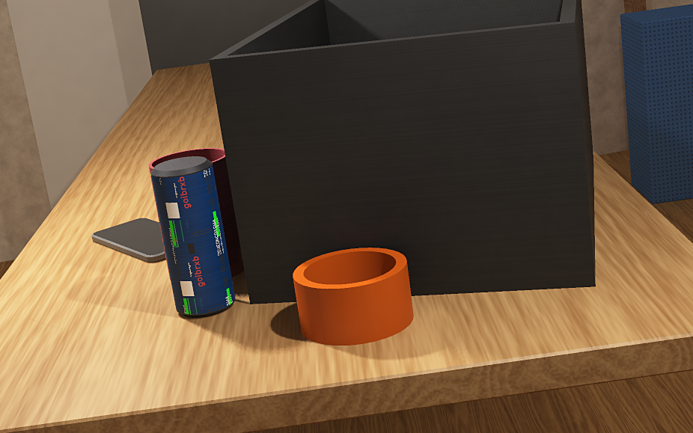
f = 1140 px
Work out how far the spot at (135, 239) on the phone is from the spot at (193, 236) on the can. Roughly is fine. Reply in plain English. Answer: Close to 27 cm.
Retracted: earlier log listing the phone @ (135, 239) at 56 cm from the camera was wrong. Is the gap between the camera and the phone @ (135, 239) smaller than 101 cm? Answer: No.
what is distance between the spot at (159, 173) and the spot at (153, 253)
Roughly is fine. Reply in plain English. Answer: About 22 cm apart.
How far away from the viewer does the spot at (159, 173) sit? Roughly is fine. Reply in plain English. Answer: It's 96 cm away.
